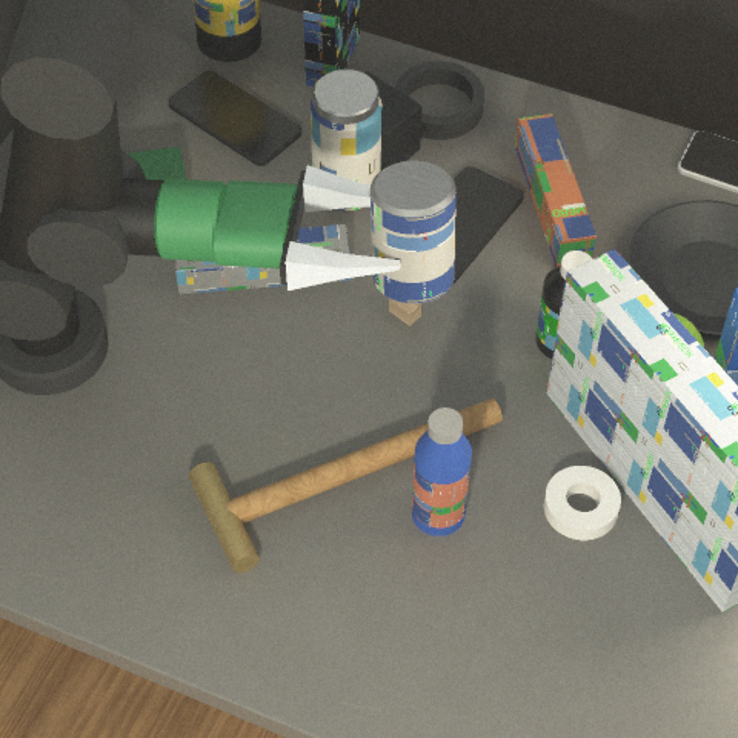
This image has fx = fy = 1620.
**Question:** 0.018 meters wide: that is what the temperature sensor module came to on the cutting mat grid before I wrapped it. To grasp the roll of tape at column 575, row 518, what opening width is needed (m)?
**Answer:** It's about 0.07 meters across.

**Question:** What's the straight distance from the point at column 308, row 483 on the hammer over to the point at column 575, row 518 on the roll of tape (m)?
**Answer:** Somewhere around 0.25 meters.

